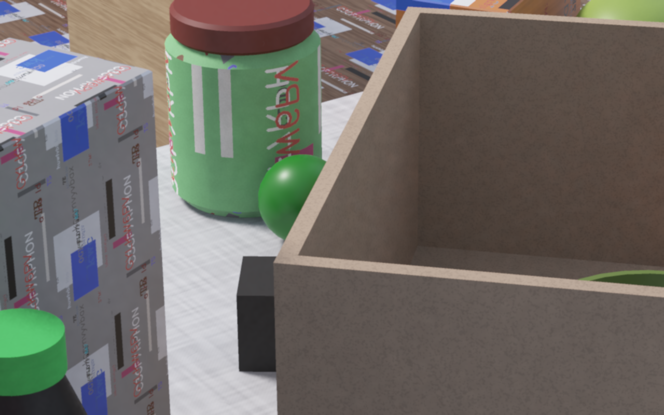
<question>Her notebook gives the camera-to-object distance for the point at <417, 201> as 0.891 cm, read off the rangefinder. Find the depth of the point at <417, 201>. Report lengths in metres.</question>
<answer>About 0.891 m, going by the photo. Is 0.891 cm a typo?</answer>
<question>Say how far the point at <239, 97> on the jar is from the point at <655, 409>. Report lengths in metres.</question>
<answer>0.341 m.</answer>
